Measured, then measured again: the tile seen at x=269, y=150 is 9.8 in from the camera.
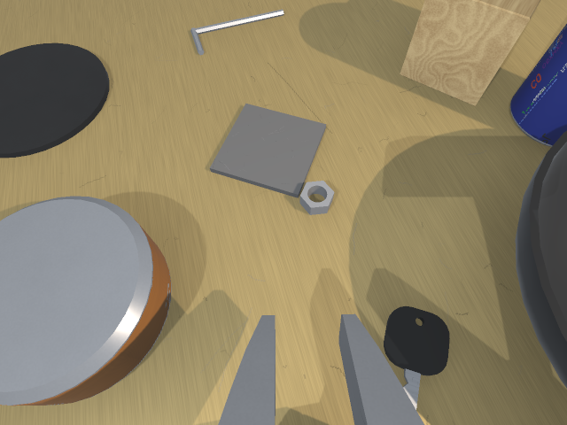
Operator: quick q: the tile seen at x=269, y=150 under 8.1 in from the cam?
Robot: no
